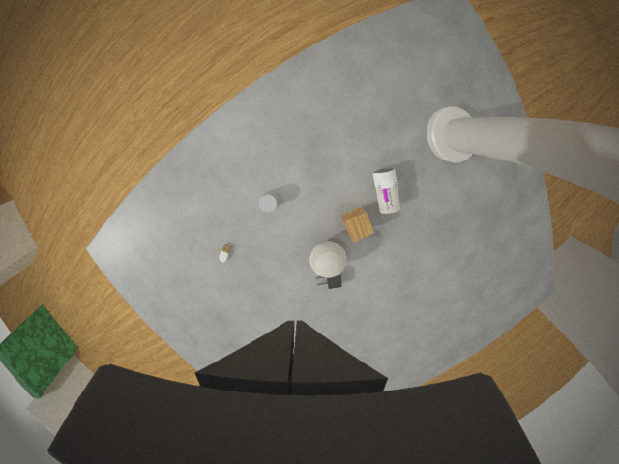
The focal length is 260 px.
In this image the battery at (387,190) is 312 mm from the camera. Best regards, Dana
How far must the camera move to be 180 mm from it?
132 mm
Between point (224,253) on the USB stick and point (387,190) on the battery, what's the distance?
approximately 241 mm
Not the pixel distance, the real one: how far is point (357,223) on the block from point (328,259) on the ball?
approximately 58 mm
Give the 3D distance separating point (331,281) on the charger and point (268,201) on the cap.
approximately 147 mm
